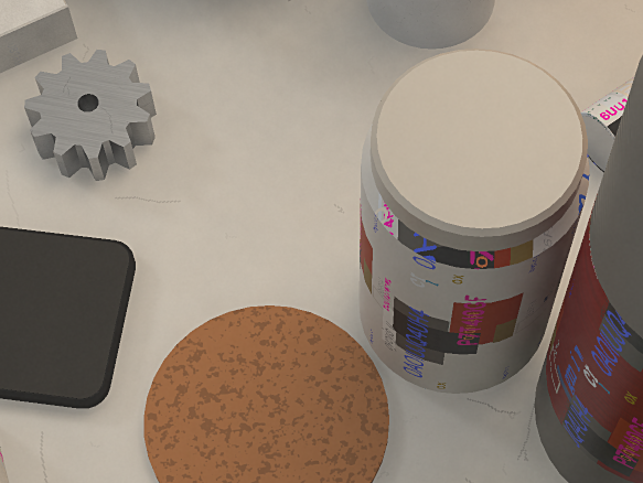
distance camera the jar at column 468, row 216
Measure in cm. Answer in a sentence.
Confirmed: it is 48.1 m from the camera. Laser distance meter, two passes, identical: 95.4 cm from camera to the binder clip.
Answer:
About 48.1 cm, going by the photo. Is 48.1 m a typo?
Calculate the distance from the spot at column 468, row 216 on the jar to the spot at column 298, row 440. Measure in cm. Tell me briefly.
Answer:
Somewhere around 15.5 cm.
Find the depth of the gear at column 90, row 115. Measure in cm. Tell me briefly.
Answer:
64.5 cm.
